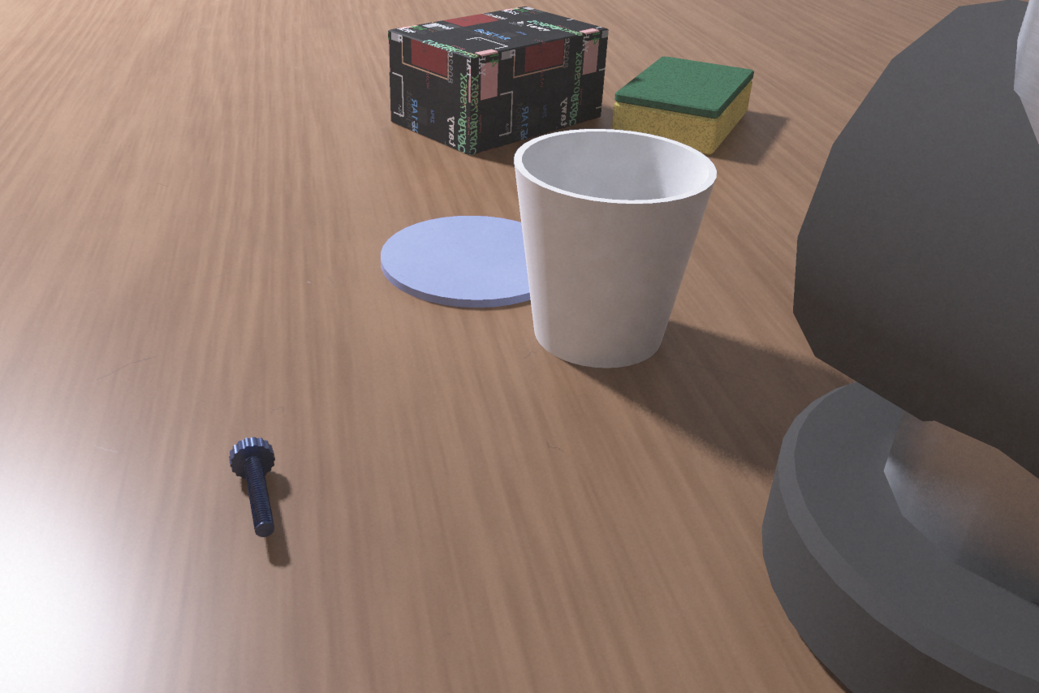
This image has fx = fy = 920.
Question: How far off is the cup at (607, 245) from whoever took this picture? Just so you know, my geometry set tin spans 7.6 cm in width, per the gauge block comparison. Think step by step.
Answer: Physical size ≈ 6.6 cm
Endpoints: (525, 257), (696, 236)
Size in the image = √((696 - 525)² + (257 - 236)²) = 172 px
Depth = focal length × physical size / size in the image = 920 × 6.6 / 172 = 35.3 cm
